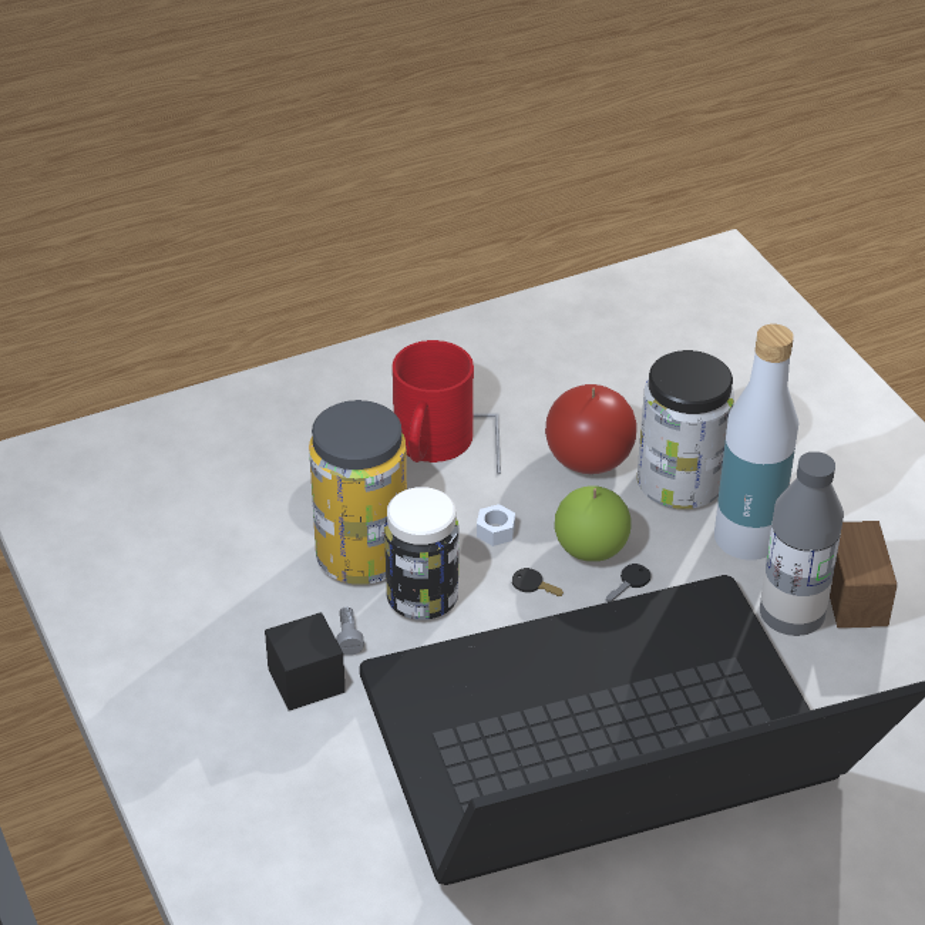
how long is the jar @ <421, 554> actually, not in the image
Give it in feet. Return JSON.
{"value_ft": 0.4}

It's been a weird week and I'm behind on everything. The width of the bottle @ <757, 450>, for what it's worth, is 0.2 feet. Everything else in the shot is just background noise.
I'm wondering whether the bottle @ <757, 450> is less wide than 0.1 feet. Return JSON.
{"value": false}

